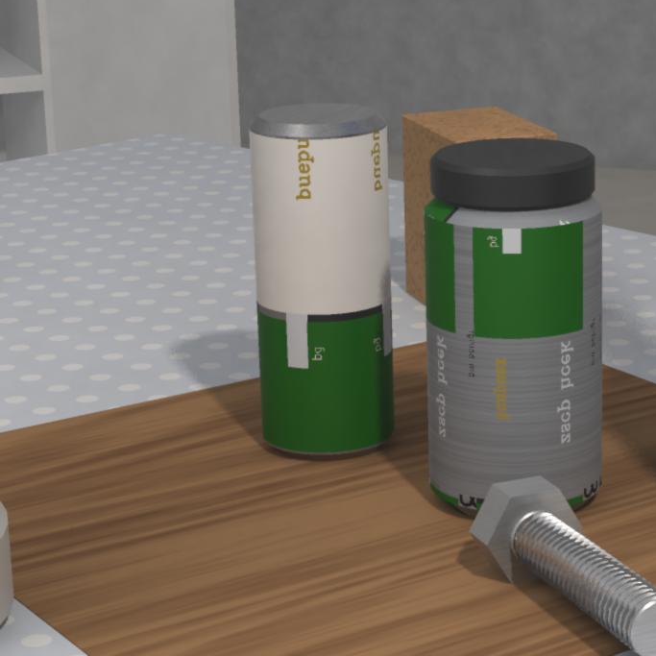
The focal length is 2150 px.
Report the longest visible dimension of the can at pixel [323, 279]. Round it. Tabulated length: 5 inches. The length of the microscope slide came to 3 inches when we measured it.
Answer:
The answer is 5 inches.
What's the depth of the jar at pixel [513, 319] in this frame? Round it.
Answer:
The depth is 27 inches.
